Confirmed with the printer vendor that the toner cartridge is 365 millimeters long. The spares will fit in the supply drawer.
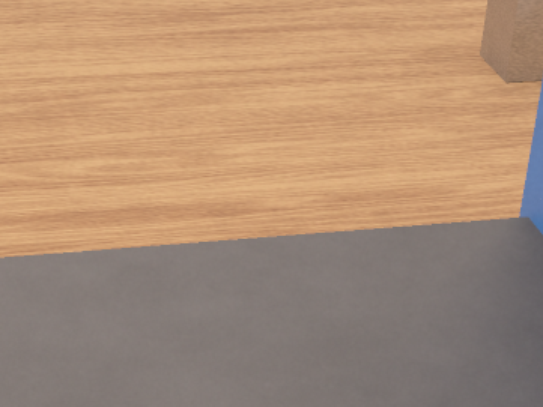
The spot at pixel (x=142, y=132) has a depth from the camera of 2941 millimeters.
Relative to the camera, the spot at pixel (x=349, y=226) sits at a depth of 2651 millimeters.
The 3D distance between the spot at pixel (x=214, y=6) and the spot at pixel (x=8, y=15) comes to 517 millimeters.
